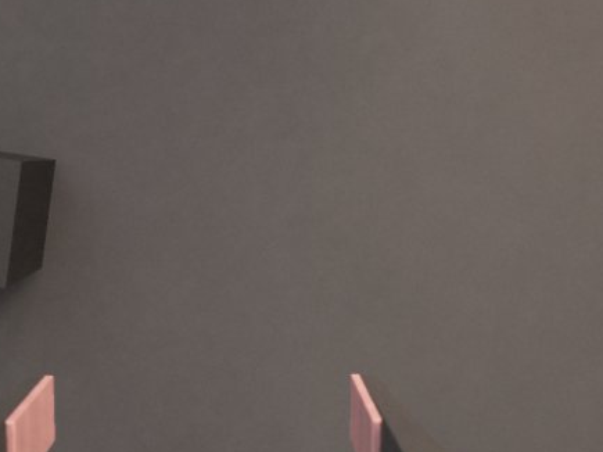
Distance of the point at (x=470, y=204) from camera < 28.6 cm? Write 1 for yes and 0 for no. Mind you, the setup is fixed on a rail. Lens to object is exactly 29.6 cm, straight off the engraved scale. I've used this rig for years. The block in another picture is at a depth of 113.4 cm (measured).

0

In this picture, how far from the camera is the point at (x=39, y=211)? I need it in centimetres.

27.2

